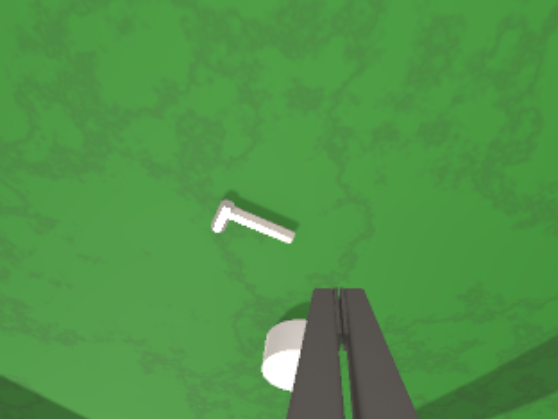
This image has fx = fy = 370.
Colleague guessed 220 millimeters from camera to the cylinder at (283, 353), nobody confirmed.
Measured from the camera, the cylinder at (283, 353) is 245 millimeters away.
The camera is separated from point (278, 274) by 238 millimeters.
